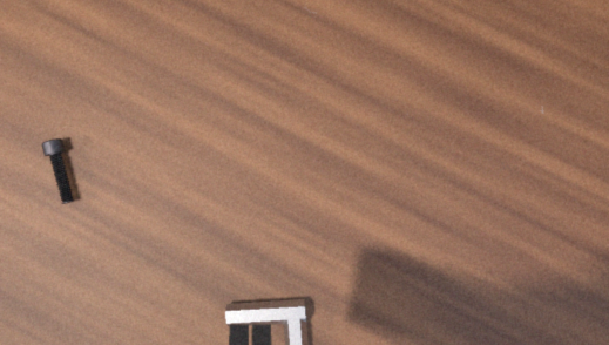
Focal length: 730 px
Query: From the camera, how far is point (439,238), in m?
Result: 0.209 m
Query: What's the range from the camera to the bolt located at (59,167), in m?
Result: 0.209 m
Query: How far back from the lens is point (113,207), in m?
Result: 0.213 m
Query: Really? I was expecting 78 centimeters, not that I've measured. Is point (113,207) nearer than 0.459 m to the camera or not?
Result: yes
